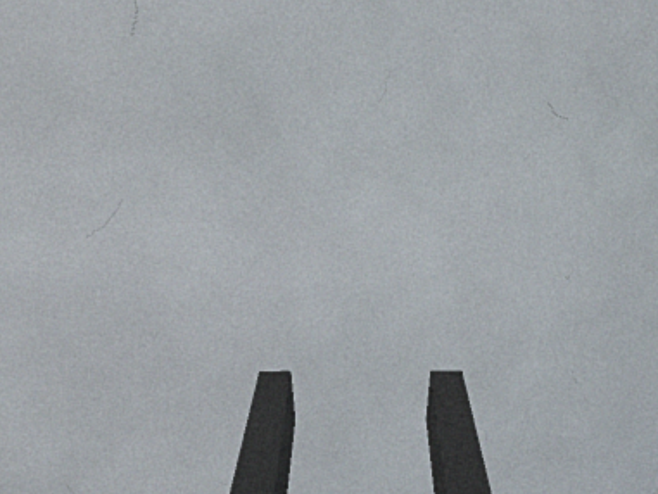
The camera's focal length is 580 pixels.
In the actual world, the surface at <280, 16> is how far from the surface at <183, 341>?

115 mm

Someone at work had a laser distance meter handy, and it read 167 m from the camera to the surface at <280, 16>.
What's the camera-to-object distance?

It looks closer to 167 mm, so I'd double-check that 167 m.

